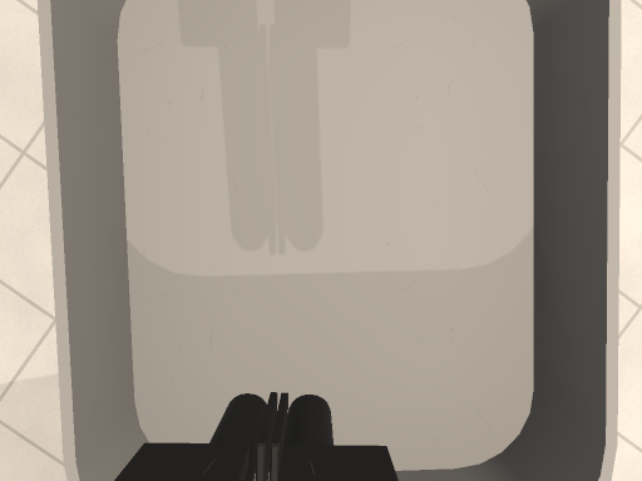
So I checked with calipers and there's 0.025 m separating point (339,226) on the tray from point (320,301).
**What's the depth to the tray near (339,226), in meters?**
~0.143 m

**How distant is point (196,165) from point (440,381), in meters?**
~0.105 m

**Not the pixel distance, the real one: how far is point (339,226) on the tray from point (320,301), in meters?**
0.025 m

